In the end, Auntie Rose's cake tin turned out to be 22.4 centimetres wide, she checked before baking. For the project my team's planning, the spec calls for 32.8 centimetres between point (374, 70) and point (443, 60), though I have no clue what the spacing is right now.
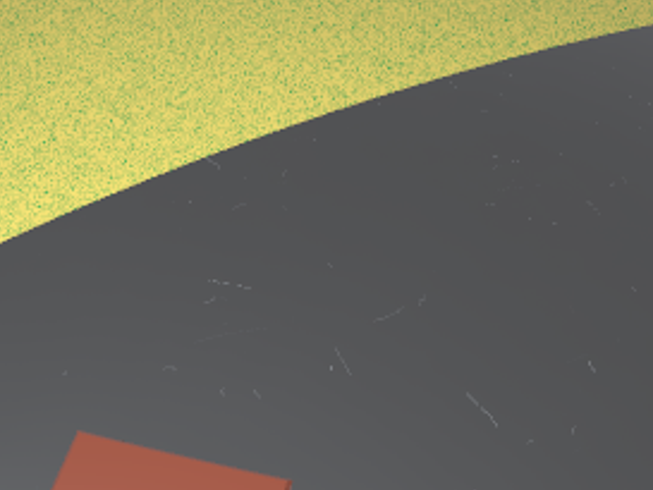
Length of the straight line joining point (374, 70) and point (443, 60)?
30.2 centimetres
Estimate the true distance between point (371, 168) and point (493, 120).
10.4 centimetres
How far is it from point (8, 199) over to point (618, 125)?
147.2 centimetres
